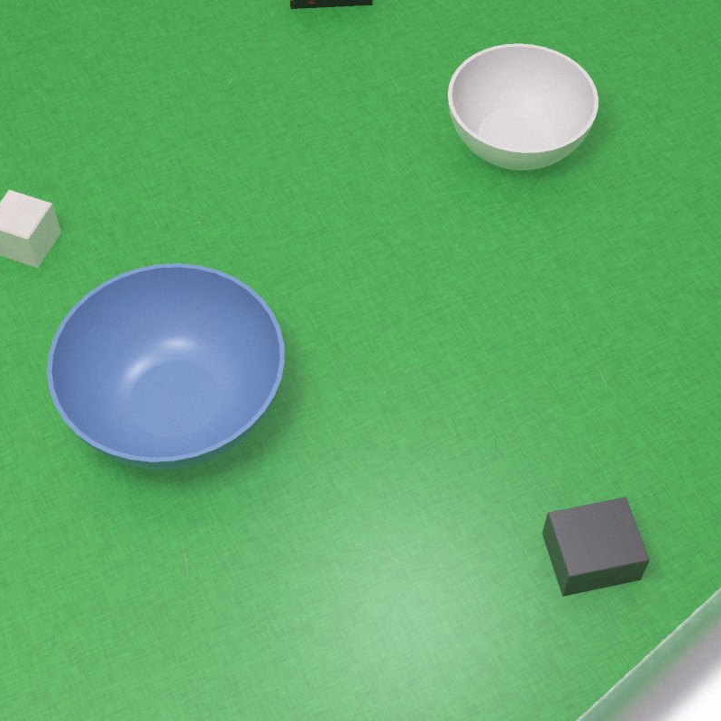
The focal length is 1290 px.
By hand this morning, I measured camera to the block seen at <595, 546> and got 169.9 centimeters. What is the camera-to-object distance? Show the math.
Distance from the camera = 169.9 cm (as stated)
Answer: 169.9 cm
